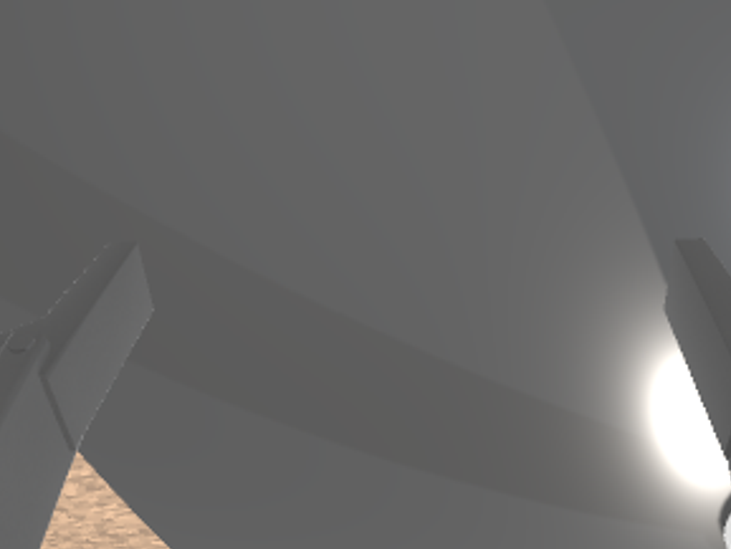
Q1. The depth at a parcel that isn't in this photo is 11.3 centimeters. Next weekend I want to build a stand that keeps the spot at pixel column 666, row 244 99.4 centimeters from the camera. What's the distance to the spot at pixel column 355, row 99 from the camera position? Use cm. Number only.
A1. 28.3

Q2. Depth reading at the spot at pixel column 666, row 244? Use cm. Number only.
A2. 30

